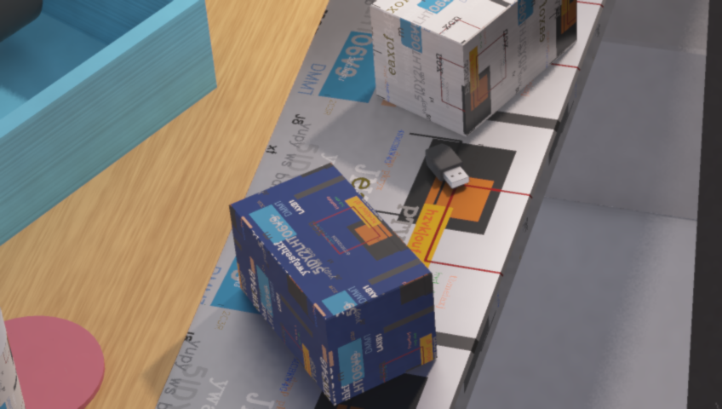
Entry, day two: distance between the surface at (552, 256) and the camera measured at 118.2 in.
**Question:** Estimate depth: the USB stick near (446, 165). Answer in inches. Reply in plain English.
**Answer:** It's 63.4 in away.

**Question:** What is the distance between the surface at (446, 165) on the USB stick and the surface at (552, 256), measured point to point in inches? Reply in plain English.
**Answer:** I get 55.6 in.

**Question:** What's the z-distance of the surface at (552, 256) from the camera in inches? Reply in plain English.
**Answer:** From what you told me, 118.2 in.

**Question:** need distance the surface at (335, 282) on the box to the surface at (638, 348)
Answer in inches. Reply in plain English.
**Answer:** I get 58.9 in.

